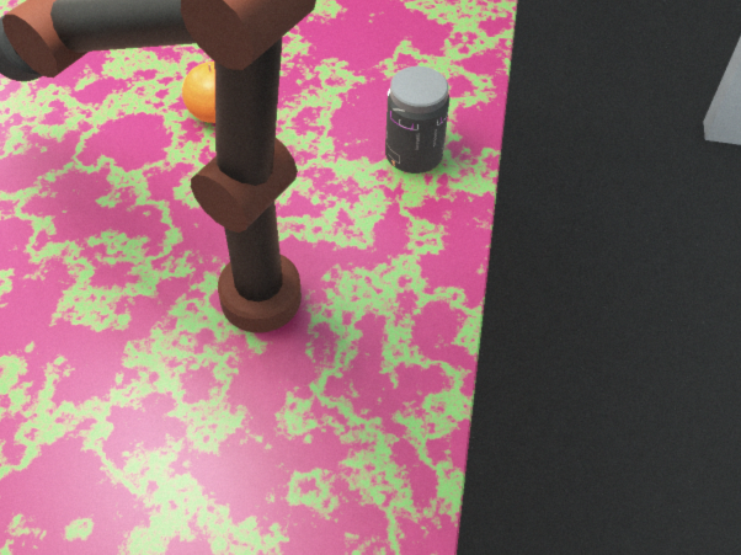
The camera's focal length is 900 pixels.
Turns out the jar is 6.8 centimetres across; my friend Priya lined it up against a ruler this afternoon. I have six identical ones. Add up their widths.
40.8 centimetres
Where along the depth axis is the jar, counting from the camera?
Approx. 99.6 centimetres
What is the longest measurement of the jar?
Approx. 12.6 centimetres
